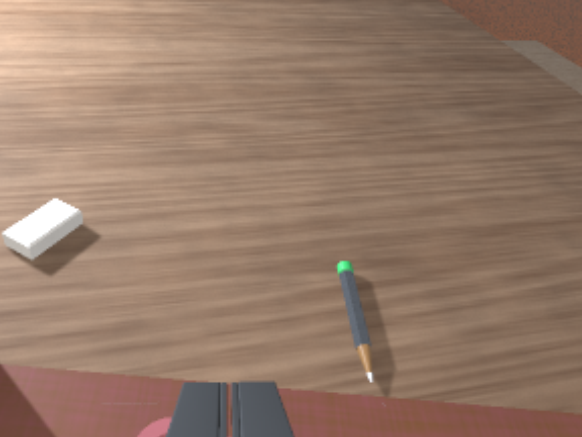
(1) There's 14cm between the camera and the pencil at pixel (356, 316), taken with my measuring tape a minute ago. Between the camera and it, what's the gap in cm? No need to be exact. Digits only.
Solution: 14
